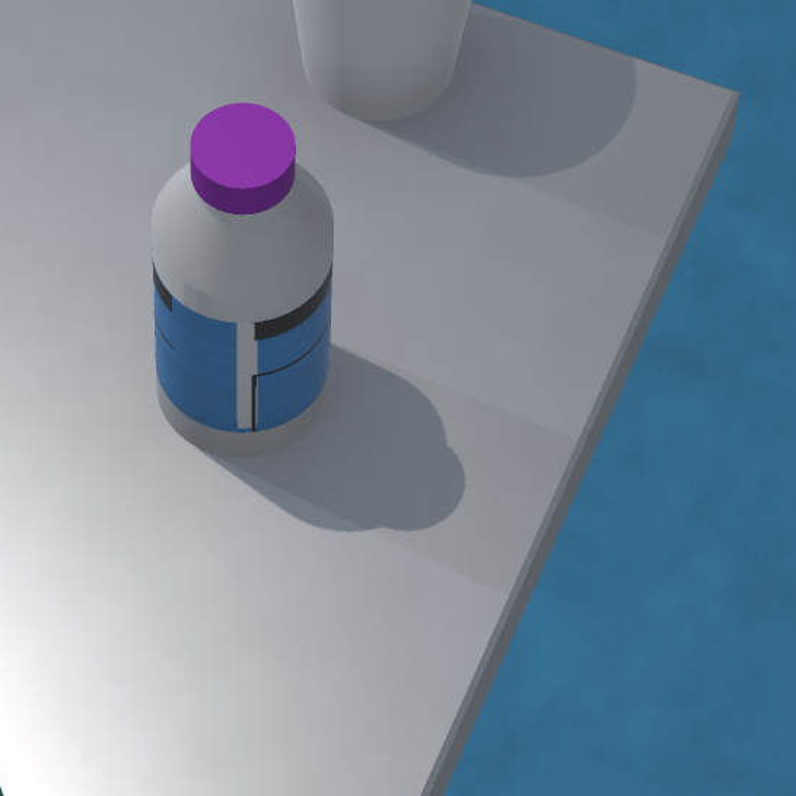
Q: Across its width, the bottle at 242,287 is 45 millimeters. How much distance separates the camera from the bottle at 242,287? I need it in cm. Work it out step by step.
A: Real size ≈ 4.5 cm (from the question)
Edge pixels: (153, 280), (331, 280)
Apparent size = 331 - 153 = 178 px
Focal length ≈ 4040 px
Depth = focal length × real size / apparent size = 4040 × 4.5 / 178 = 102.1 cm
